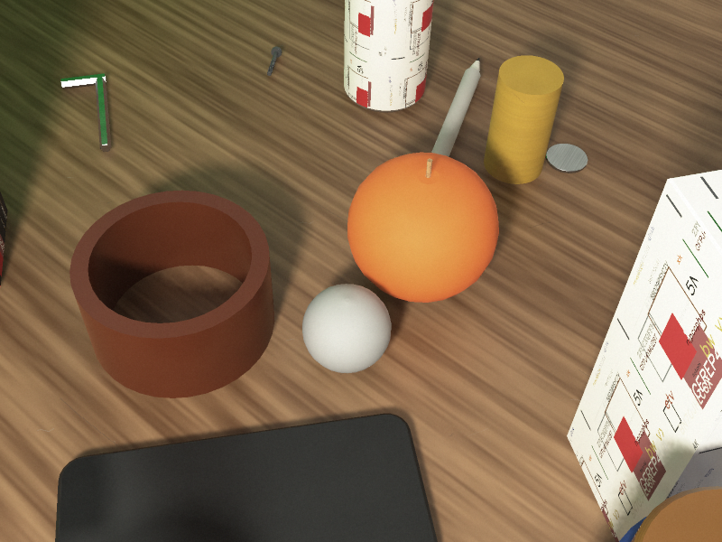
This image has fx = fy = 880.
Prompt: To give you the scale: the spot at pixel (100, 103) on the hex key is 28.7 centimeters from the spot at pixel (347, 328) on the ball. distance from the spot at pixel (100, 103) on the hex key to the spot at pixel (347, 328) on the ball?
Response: 28.7 centimeters

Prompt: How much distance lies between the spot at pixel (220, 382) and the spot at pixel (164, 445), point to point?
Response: 4.7 centimeters

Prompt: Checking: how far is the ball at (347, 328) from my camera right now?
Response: 45 centimeters

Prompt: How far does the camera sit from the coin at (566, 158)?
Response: 60 centimeters

